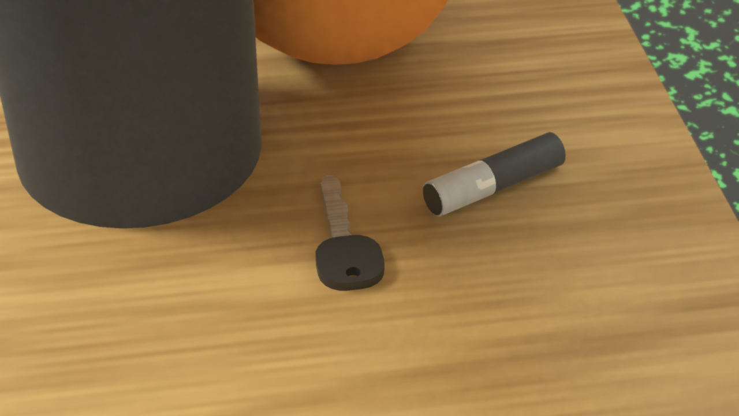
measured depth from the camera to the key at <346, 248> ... 351 millimeters
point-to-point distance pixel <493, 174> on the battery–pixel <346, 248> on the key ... 49 millimeters
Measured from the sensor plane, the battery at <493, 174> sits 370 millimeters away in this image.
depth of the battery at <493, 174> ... 370 millimeters
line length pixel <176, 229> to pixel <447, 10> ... 141 millimeters
